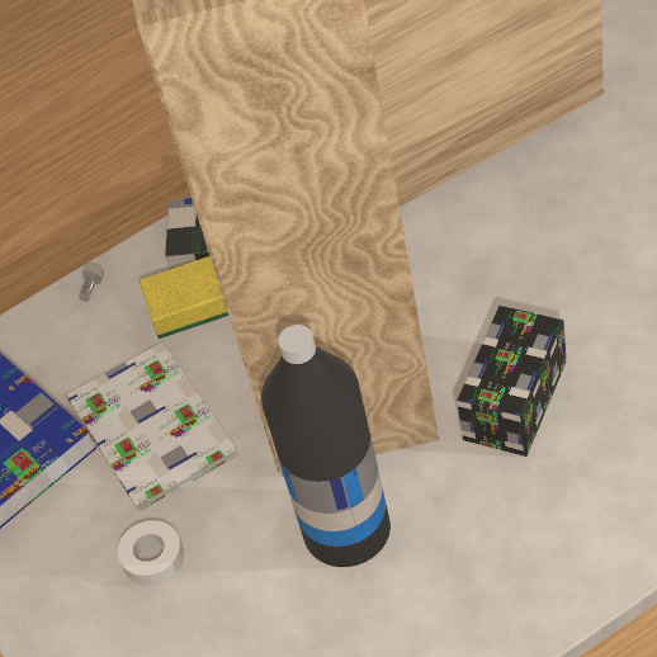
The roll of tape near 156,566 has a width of 6 cm.
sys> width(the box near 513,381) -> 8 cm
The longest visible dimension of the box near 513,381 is 14 cm.
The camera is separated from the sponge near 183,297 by 182 cm.
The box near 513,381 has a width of 8 cm.
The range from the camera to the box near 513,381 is 165 cm.
